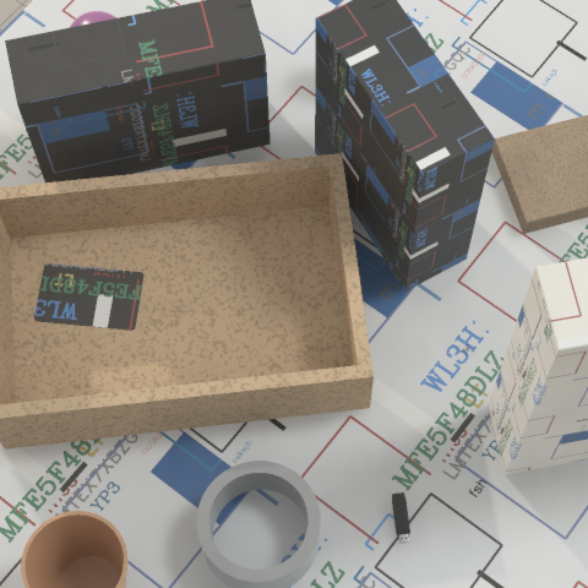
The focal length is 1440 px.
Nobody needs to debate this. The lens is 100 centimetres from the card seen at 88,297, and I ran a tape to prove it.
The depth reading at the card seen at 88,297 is 100 centimetres.
